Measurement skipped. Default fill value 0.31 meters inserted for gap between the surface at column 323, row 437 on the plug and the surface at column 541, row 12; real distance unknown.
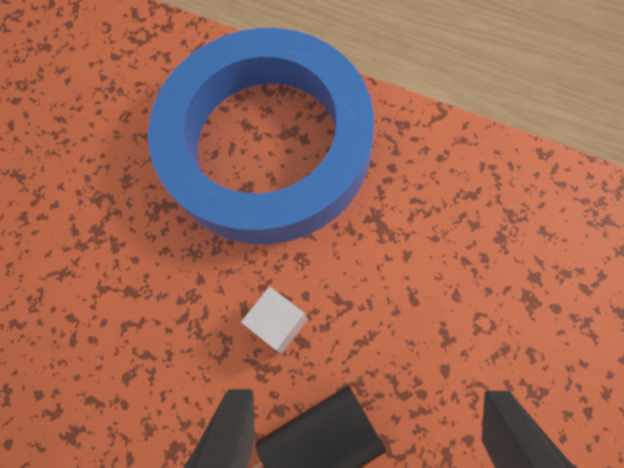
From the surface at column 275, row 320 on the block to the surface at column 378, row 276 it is 0.057 meters.
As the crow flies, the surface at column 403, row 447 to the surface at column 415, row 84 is 1.21 meters.
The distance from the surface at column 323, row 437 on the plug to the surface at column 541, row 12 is 1.469 meters.
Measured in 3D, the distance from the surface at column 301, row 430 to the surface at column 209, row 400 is 0.056 meters.
